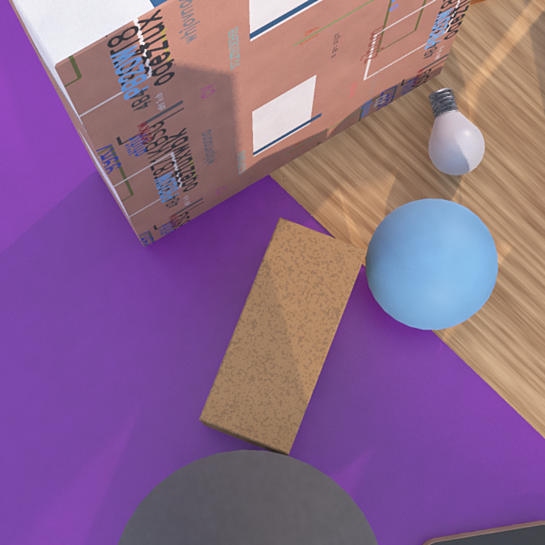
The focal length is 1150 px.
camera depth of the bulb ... 60.1 cm
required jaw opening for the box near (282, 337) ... 4.5 cm
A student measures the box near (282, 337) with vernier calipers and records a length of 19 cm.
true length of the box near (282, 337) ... 19 cm
